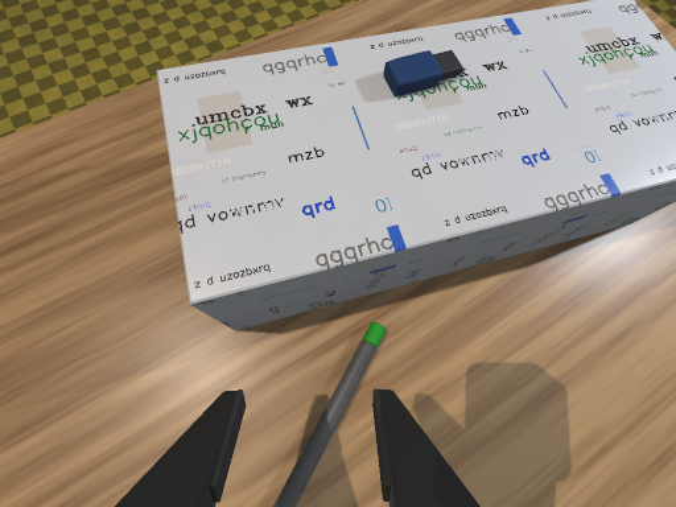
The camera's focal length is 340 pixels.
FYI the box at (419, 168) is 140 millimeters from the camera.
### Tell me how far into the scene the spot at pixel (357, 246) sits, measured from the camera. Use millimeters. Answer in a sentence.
The camera is separated from the spot at pixel (357, 246) by 127 millimeters.

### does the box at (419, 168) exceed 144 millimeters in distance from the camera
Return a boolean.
False

